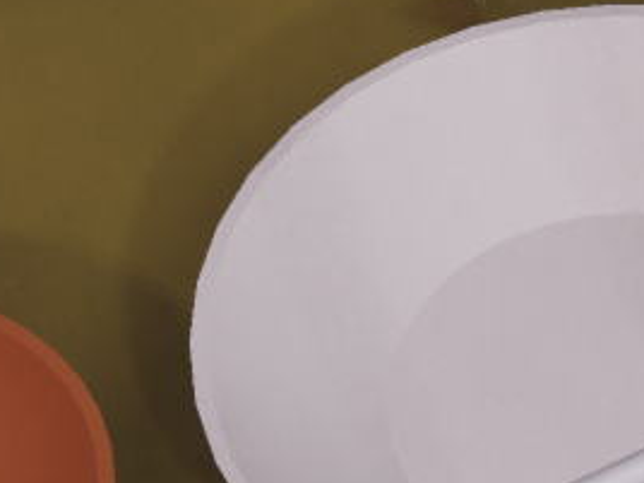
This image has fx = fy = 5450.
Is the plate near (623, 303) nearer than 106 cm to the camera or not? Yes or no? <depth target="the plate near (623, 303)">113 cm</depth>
No
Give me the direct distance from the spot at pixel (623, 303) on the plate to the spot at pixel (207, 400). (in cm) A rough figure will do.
10 cm
